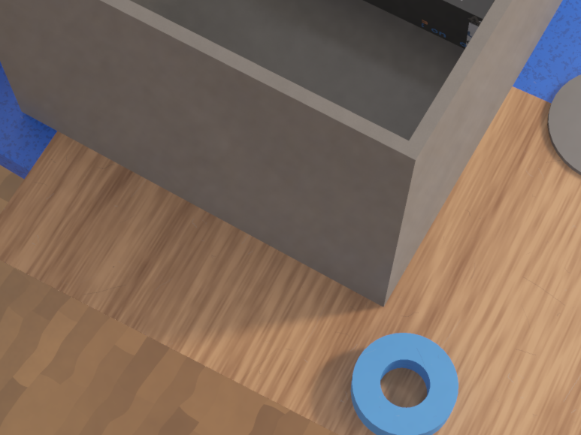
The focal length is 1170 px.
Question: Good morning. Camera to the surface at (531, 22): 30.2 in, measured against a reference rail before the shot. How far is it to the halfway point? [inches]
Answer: 15.1 in

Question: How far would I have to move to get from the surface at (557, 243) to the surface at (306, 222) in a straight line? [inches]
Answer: 7.5 in

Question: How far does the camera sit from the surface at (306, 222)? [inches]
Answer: 29.1 in

